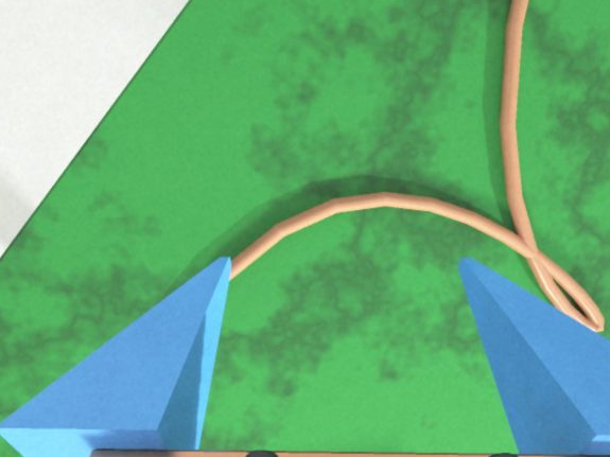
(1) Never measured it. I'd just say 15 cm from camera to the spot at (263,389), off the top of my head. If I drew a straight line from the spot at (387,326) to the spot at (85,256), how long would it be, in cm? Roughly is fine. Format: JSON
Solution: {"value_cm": 14}
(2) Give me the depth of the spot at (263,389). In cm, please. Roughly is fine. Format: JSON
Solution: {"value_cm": 18}
